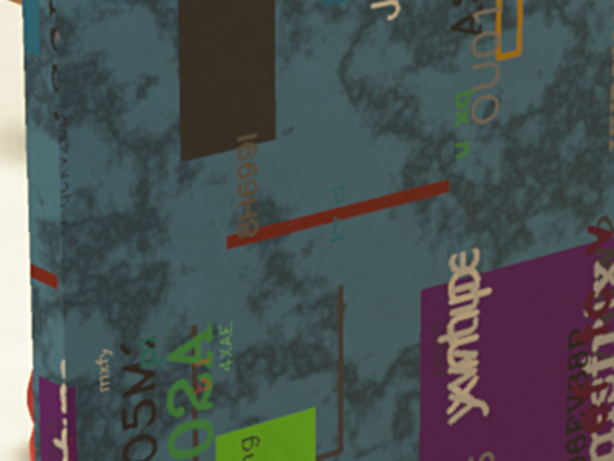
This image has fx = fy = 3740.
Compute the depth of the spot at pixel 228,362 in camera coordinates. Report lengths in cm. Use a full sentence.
The distance between the lens and the spot at pixel 228,362 is 133 cm.
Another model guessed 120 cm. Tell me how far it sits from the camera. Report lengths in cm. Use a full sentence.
The spot at pixel 228,362 is at a depth of 133 cm.
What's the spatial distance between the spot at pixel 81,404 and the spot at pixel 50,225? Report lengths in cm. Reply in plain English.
Straight-line distance, the spot at pixel 81,404 to the spot at pixel 50,225: 7 cm.
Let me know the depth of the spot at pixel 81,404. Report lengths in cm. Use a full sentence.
In camera coordinates, the spot at pixel 81,404 has a depth of 129 cm.
